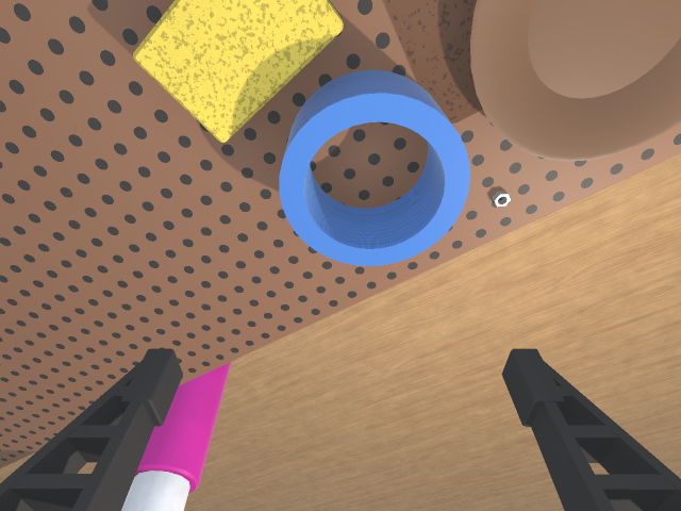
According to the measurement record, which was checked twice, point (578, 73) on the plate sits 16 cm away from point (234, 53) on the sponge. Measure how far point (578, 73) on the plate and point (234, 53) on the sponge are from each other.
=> 16 cm
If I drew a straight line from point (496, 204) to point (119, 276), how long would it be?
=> ~25 cm
